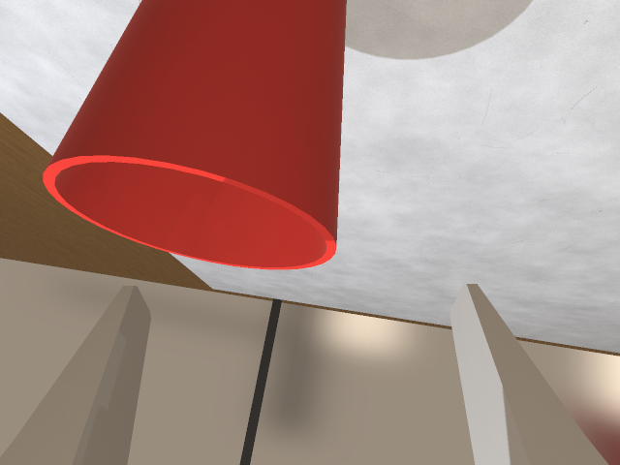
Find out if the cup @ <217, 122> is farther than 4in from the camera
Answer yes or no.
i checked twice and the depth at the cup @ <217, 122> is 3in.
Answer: No.
